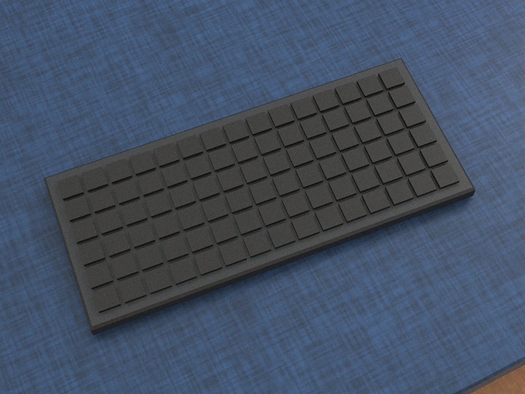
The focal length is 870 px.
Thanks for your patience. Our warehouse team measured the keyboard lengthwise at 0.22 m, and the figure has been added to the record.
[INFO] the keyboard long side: 0.22 m
